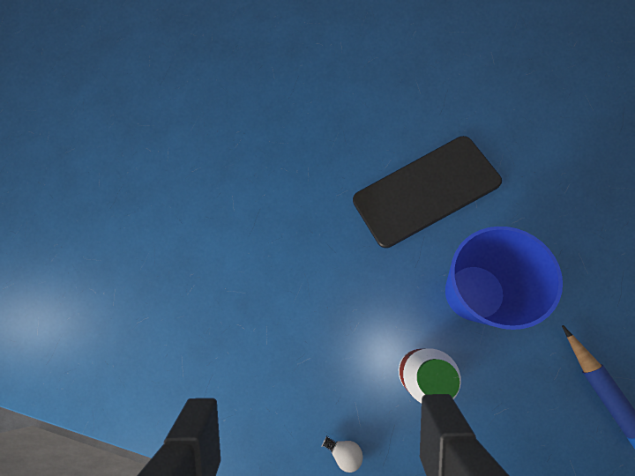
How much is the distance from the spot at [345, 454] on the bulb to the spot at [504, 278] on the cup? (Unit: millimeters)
233
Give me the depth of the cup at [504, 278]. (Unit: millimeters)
372
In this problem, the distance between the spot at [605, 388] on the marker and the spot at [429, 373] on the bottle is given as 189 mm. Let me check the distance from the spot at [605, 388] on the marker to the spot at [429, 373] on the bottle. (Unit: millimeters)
189
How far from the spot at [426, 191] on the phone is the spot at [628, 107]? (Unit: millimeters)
258
